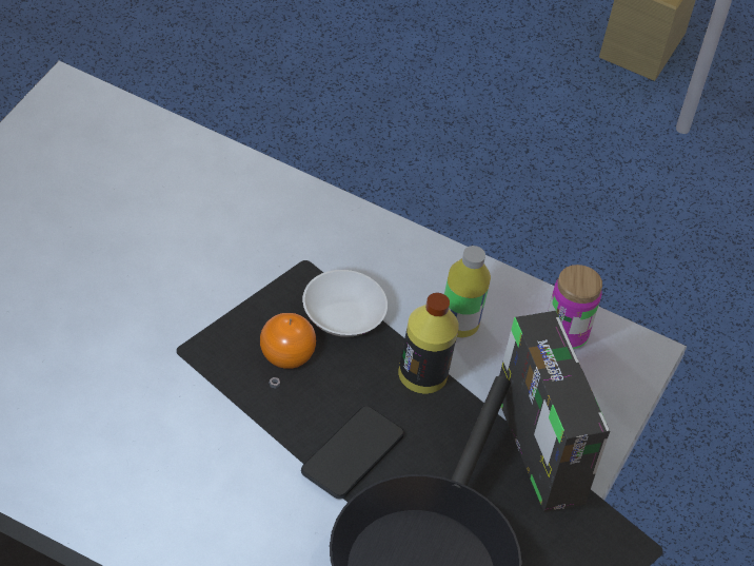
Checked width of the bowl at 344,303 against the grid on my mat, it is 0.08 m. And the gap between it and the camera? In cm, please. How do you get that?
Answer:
Actual span ≈ 8.0 cm, as given
Edges: (303, 303), (387, 303)
Span in pixels = 387 - 303 = 84 px
Focal length ≈ 2030 px
Distance from the camera = focal length · actual span / span in pixels = 2030 · 8.0 / 84 = 193.3 cm
